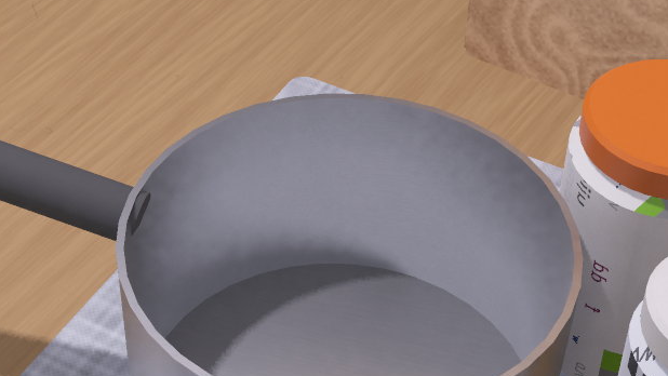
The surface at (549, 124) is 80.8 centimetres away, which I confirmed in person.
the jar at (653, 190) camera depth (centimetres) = 60.1
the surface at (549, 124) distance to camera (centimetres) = 80.8
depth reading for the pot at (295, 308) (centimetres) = 70.4
